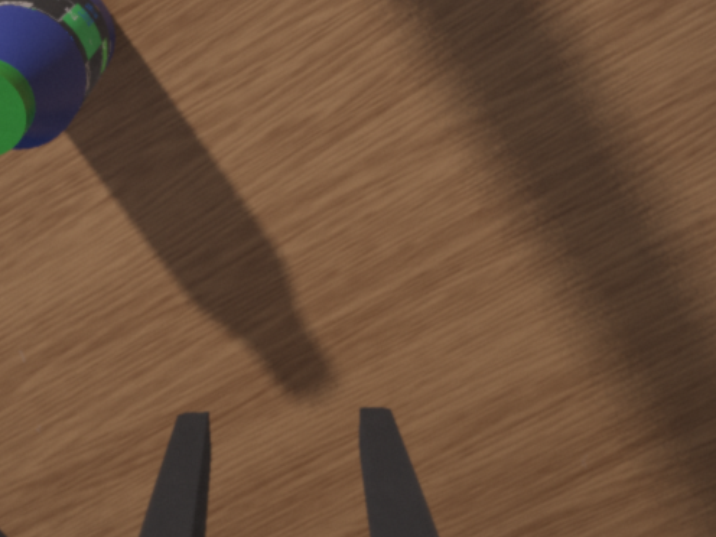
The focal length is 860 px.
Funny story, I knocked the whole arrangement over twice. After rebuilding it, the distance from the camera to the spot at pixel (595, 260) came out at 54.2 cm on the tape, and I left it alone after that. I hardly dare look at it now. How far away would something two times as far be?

That would be 108.4 cm.

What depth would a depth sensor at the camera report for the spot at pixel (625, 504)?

63.5 cm from the camera.

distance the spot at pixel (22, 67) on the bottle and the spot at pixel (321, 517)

It comes to 39.6 cm.

